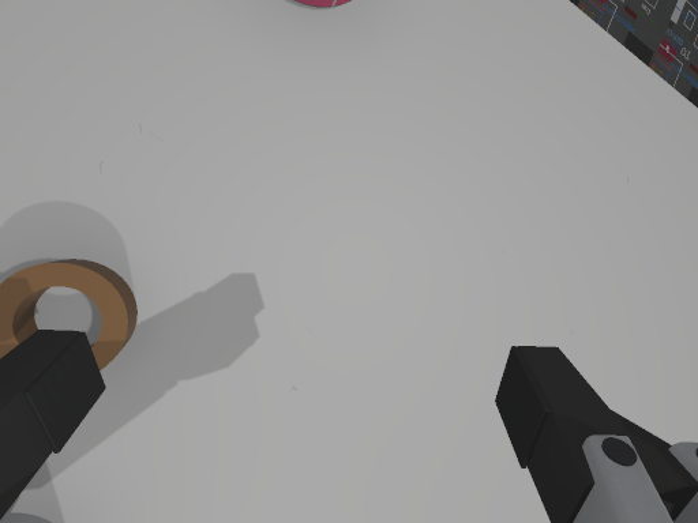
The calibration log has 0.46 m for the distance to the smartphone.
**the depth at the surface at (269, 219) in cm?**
20.5

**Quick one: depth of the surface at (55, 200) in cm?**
17.6

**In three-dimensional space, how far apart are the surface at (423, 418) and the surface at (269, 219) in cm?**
15.3

